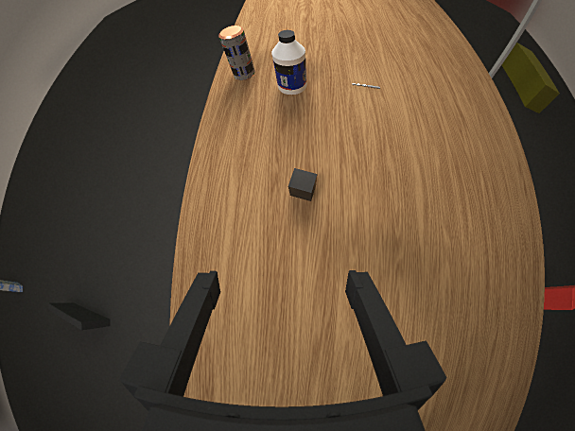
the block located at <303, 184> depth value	361 millimetres.
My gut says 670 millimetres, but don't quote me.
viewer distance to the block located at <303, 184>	361 millimetres.
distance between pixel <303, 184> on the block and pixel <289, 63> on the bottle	238 millimetres.
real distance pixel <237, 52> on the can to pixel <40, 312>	2642 millimetres.
